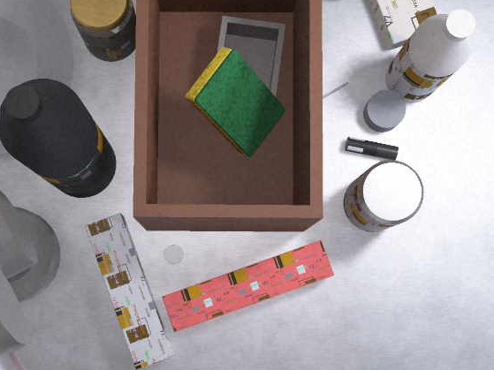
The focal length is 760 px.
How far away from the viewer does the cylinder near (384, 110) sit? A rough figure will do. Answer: 37 in
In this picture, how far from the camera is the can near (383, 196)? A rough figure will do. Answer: 34 in
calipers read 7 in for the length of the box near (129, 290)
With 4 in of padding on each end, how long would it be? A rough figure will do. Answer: 15 in
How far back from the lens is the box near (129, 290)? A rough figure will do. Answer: 35 in
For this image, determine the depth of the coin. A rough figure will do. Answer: 36 in
